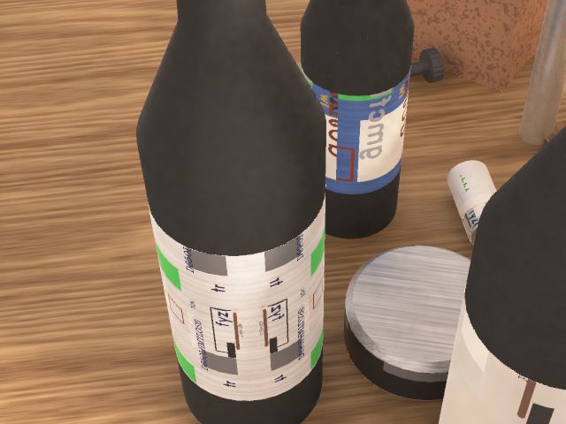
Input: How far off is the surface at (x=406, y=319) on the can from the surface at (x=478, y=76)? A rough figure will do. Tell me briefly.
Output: Approximately 10 in.
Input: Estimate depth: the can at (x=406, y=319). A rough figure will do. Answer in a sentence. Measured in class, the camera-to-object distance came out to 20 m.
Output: About 20 in, going by the photo. Is 20 m a typo?
